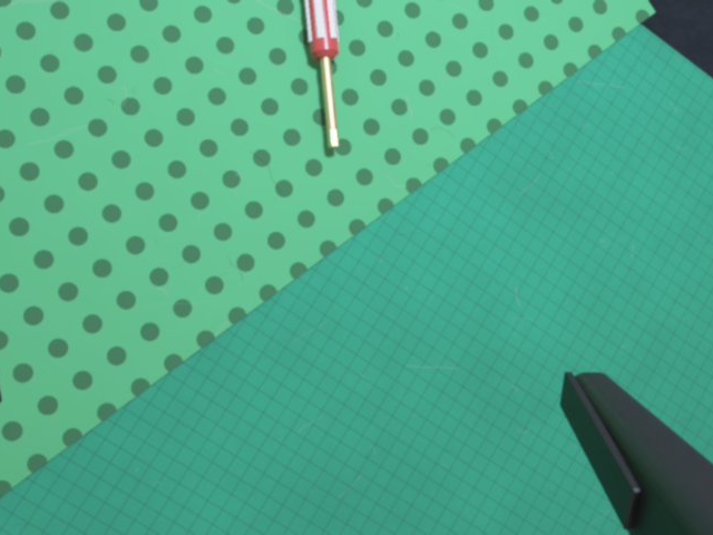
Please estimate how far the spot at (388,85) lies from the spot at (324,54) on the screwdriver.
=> Around 4.7 cm
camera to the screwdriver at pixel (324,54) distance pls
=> Around 42.3 cm
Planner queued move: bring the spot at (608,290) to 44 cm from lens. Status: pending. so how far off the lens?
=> Around 47.1 cm
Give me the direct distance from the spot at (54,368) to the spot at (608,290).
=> Around 34.3 cm
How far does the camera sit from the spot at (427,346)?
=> Around 44.2 cm
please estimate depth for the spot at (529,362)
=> Around 45.5 cm
